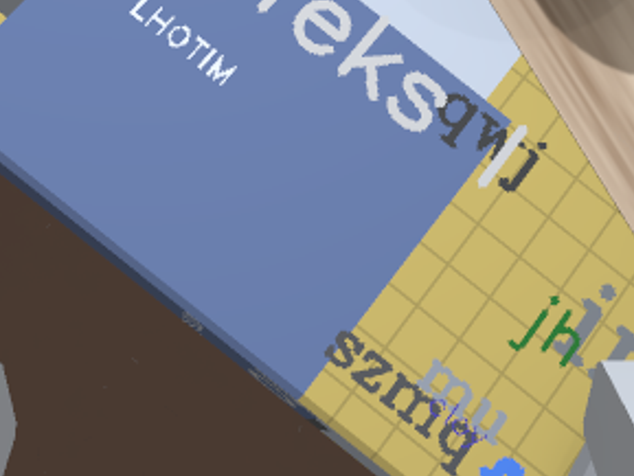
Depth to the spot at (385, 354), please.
Close to 8.9 in.
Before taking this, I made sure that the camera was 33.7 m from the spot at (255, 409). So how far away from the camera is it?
It looks closer to 33.7 in, so I'd double-check that 33.7 m.
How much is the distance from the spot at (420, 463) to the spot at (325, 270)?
I'd say 2.1 in.
